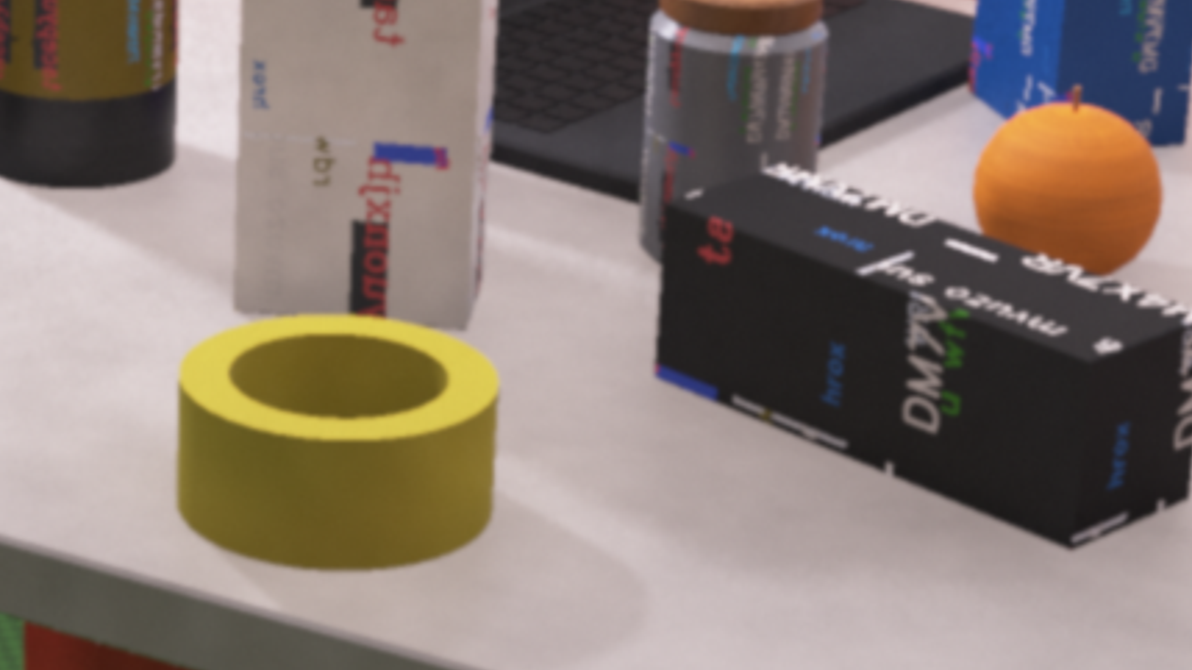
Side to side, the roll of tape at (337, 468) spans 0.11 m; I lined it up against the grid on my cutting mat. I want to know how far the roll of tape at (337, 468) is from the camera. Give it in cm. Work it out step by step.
Physical size = 11.0 cm (from the question)
Edge pixels: (180, 439), (494, 447)
Apparent size = √((494 - 180)² + (447 - 439)²) = 314 px
Focal length ≈ 3960 px
Depth = focal length × physical size / apparent size = 3960 × 11.0 / 314 = 138.7 cm
